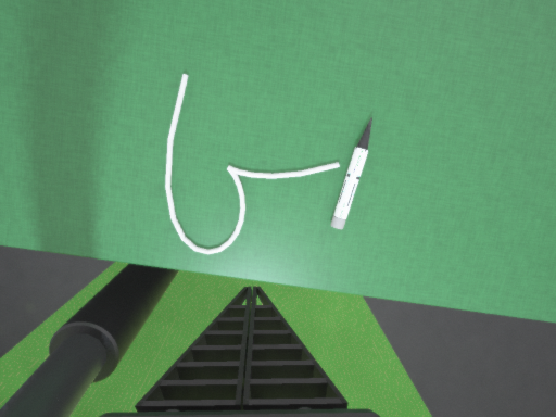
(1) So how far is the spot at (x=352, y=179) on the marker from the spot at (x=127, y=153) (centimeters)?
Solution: Roughly 27.3 cm
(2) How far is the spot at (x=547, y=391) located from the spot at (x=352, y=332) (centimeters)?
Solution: Roughly 116.5 cm
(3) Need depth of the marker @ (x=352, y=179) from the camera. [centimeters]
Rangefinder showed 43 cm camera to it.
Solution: 43 cm
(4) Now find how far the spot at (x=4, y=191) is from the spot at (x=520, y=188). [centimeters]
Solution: Roughly 64.3 cm
